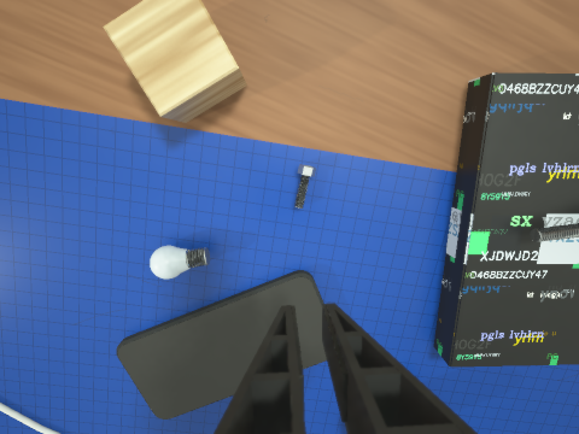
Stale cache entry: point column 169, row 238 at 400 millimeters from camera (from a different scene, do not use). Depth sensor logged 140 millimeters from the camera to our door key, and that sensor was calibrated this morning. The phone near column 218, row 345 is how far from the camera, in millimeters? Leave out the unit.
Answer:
208
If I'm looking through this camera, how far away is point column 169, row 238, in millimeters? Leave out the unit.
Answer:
197
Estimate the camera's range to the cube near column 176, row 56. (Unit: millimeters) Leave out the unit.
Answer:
134
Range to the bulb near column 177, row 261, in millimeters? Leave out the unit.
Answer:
183
